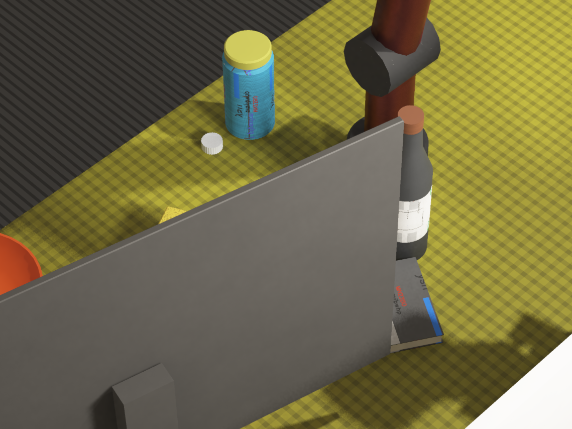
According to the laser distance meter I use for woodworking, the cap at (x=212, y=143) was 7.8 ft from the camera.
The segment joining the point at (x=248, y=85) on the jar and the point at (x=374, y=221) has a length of 1.7 ft.
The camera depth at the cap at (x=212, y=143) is 7.8 ft.
